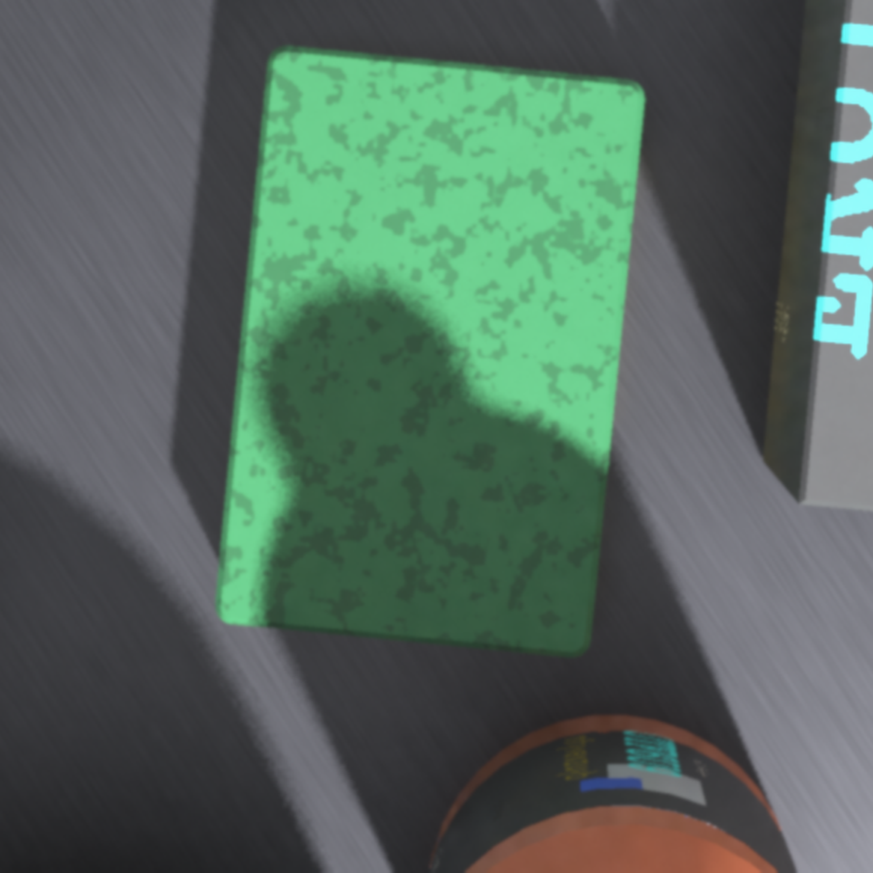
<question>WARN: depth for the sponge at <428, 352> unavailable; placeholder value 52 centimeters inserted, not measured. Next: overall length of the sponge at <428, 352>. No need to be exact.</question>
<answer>9 centimeters.</answer>
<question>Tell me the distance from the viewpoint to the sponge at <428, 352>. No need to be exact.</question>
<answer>46 centimeters.</answer>
